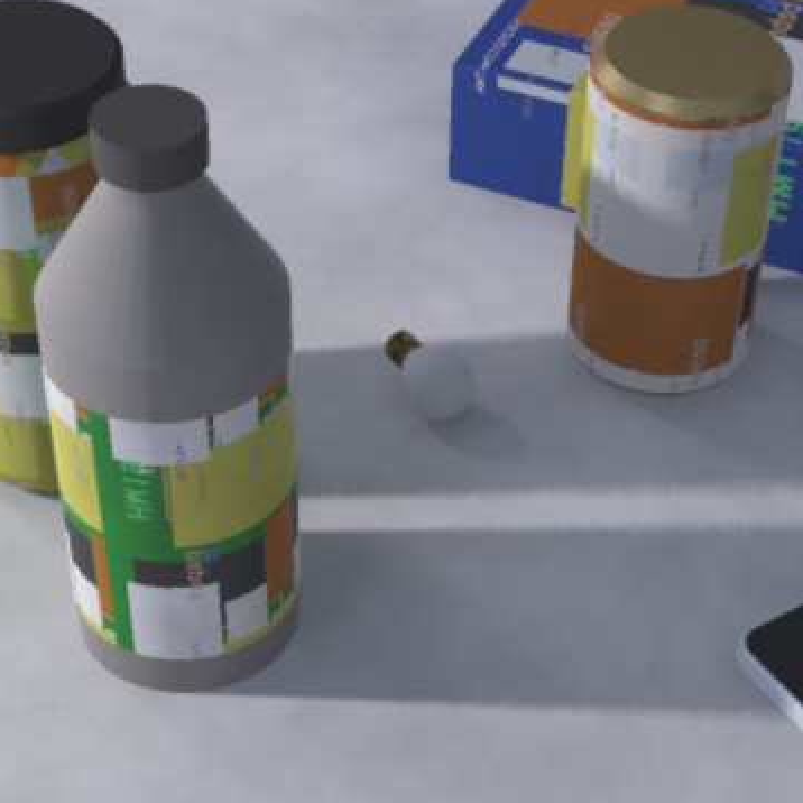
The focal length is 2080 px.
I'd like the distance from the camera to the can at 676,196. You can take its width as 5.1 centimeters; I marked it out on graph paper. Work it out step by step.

True span = 5.1 cm (given)
Endpoints: (580, 189), (769, 210)
Apparent span = sqrt((769 - 580)**2 + (210 - 189)**2) = 190 px
Distance = focal length * true span / apparent span = 2080 * 5.1 / 190 = 55.8 cm
